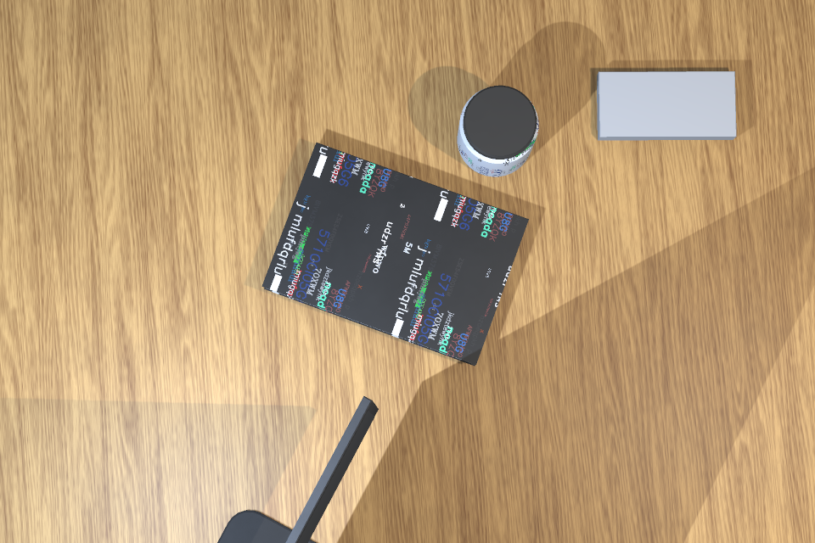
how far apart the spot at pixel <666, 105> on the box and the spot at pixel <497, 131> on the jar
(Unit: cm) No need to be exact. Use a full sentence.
As the crow flies, the spot at pixel <666, 105> on the box to the spot at pixel <497, 131> on the jar is 22 cm.
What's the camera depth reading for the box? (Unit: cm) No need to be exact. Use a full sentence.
The distance between the lens and the box is 184 cm.
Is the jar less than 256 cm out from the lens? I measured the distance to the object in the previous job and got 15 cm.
Yep
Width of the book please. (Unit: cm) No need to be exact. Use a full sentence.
The span of the book from edge to edge is 17 cm.
